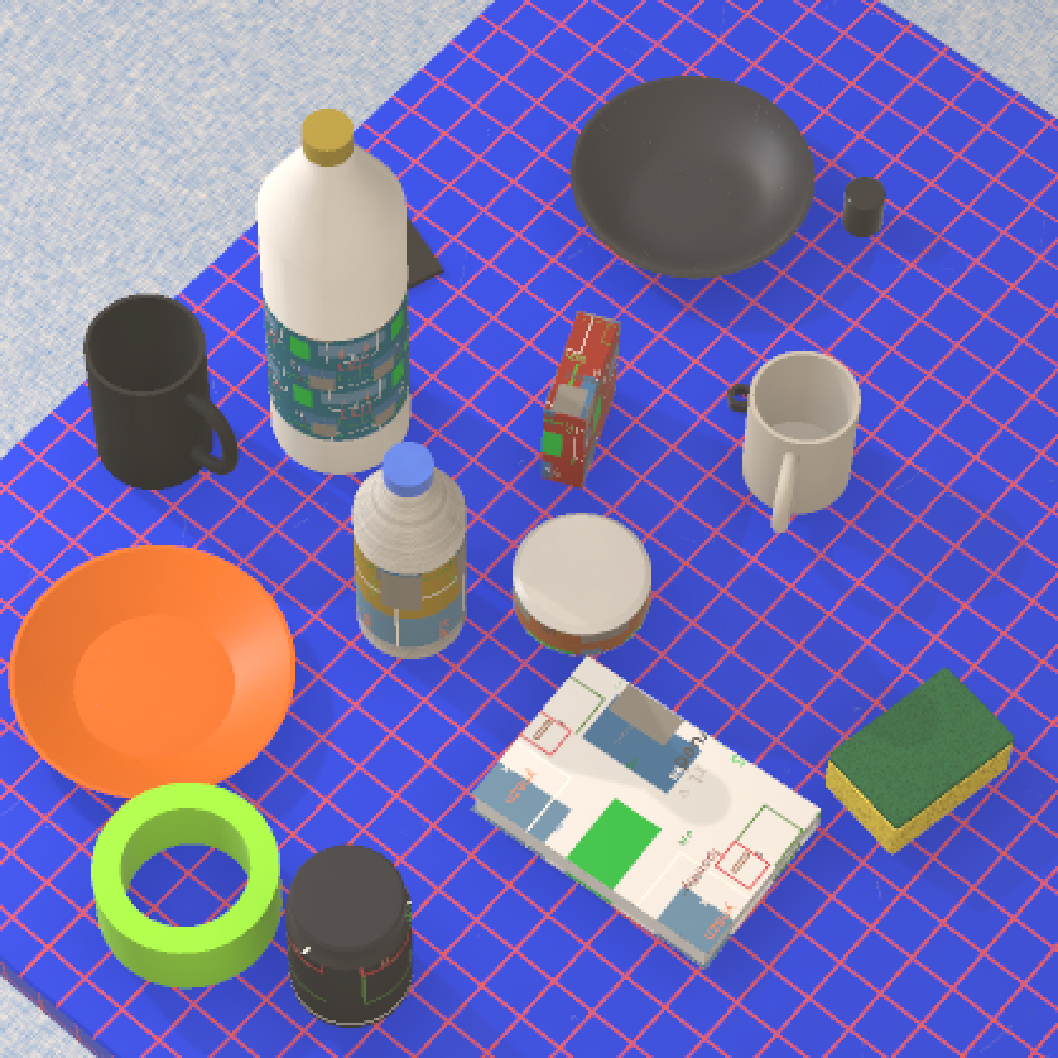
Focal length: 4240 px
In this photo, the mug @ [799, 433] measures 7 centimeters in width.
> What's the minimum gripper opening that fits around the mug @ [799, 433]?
7 centimeters.
